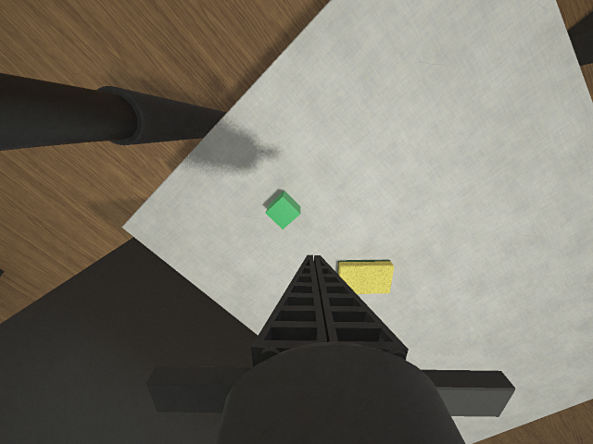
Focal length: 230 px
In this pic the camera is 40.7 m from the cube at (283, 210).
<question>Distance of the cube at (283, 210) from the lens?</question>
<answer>40.7 m can't be right. It looks like about 40.7 cm.</answer>
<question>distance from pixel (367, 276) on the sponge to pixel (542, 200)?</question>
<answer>36.2 cm.</answer>
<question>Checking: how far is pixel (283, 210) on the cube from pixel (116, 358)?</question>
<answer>51.7 cm.</answer>
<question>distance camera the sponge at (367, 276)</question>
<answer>48.1 cm.</answer>
